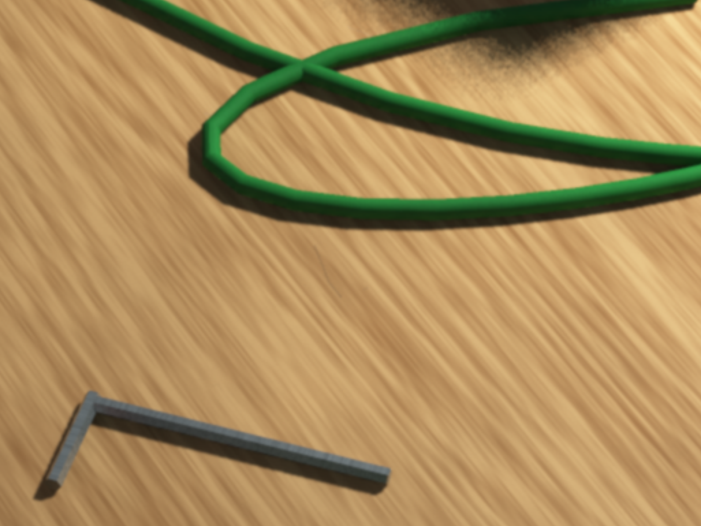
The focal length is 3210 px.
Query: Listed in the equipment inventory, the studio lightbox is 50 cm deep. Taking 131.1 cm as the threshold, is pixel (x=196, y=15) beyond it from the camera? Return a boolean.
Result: False
